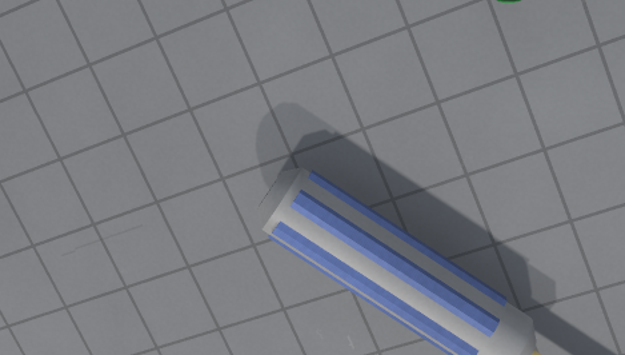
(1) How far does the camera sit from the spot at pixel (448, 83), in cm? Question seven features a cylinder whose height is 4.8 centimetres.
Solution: 21
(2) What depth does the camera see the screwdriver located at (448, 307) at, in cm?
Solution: 21
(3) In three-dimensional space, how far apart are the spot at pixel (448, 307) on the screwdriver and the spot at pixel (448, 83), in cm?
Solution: 4.4
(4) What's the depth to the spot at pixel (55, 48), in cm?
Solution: 22.3
